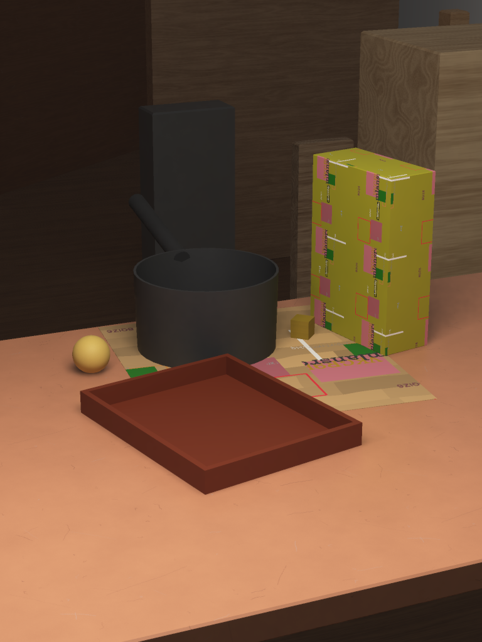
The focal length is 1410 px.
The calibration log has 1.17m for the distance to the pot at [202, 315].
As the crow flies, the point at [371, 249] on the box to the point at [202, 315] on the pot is 0.16m.
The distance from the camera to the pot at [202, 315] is 1.17m.
